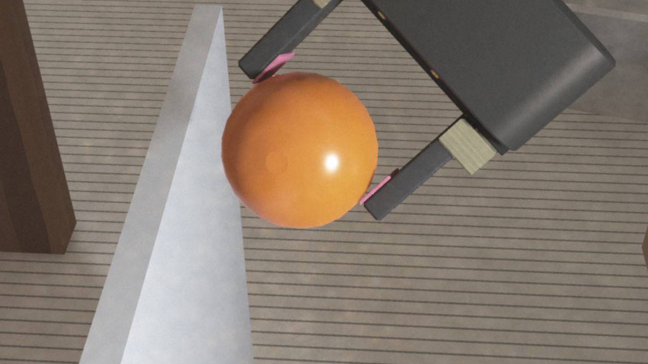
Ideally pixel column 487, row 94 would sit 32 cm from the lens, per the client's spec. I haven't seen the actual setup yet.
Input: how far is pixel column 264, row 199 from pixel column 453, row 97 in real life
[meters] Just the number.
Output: 0.095
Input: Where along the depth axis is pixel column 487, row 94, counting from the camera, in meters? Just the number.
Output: 0.404
